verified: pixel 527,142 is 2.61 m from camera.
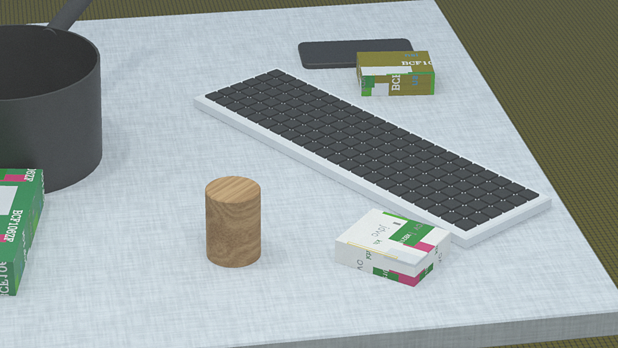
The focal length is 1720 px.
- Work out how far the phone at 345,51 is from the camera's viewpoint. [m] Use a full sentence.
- Measured from the camera, the phone at 345,51 is 1.64 m away.
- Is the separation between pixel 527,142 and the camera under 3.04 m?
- Yep
